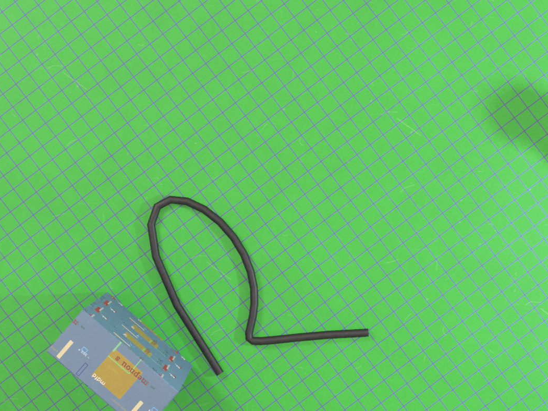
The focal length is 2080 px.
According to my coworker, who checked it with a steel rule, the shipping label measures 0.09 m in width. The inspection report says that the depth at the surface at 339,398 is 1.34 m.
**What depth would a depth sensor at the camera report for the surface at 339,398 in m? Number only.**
1.34

